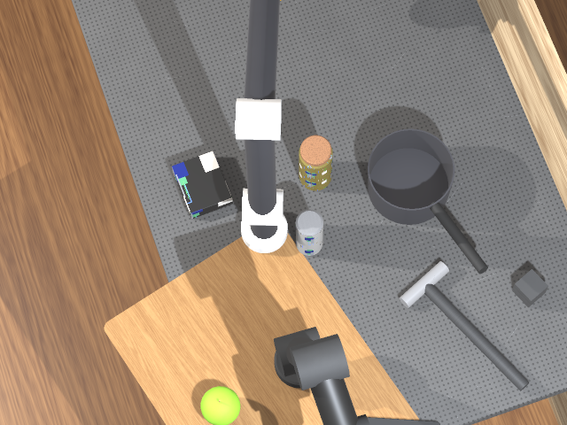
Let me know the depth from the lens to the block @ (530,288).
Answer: About 347 cm.
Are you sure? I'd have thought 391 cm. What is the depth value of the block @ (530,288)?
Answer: I'd estimate 347 cm.
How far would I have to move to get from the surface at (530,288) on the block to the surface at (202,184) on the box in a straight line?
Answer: About 67 cm.
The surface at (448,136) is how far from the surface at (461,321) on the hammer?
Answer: Roughly 40 cm in a straight line.
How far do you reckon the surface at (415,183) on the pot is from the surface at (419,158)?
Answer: I'd say 5 cm.
